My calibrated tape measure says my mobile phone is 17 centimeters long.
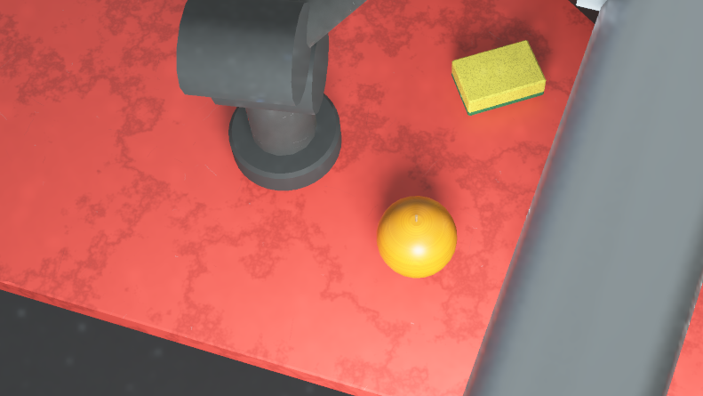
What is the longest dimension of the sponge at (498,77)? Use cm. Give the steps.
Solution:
Depth ≈ 120.2 cm
Edges: (458, 89), (538, 66)
Apparent span = √((538 − 458)² + (89 − 66)²) = 83 px
Focal length ≈ 1130 px
Actual span = depth × apparent span ÷ focal length = 120.2 × 83 ÷ 1130 = 8.8 cm
